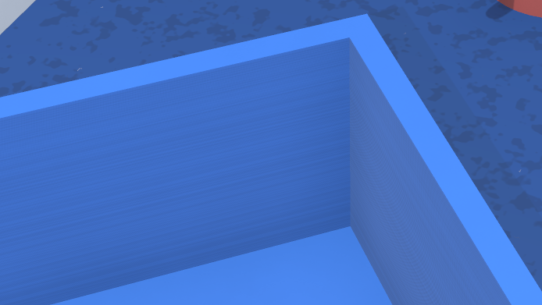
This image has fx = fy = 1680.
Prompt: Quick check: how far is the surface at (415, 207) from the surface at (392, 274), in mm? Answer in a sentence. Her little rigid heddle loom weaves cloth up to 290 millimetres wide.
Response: Measured in 3D, the distance from the surface at (415, 207) to the surface at (392, 274) is 69 millimetres.

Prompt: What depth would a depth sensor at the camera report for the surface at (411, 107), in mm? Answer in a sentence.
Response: Measured from the camera, the surface at (411, 107) is 708 millimetres away.

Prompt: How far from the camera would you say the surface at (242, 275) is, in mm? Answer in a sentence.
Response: The distance from the camera to the surface at (242, 275) is 800 millimetres.

